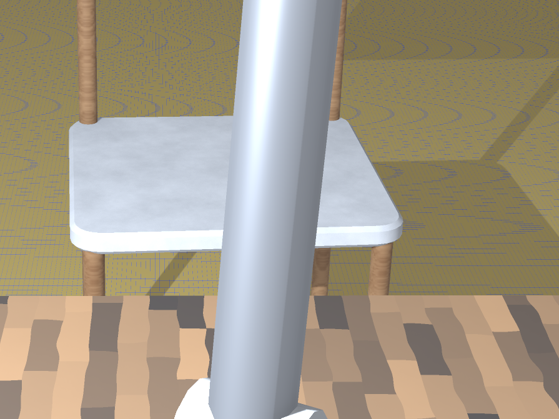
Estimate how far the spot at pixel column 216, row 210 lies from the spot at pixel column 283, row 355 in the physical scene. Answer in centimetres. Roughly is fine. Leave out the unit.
112
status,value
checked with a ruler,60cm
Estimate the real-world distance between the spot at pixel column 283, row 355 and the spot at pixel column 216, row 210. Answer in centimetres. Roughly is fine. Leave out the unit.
60
